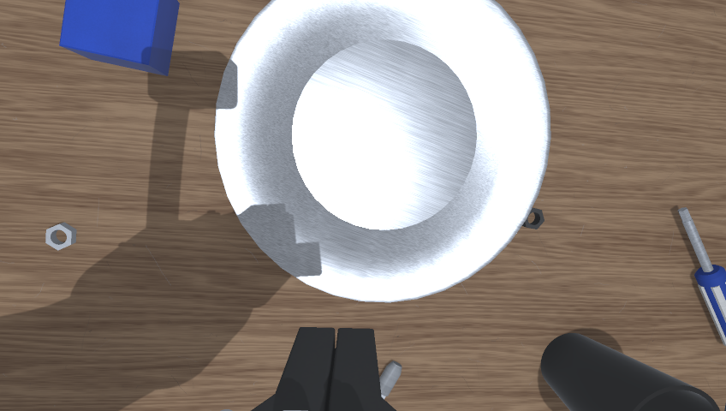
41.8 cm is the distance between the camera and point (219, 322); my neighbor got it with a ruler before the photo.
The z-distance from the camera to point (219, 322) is 41.8 cm.
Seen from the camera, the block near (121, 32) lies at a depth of 32.8 cm.
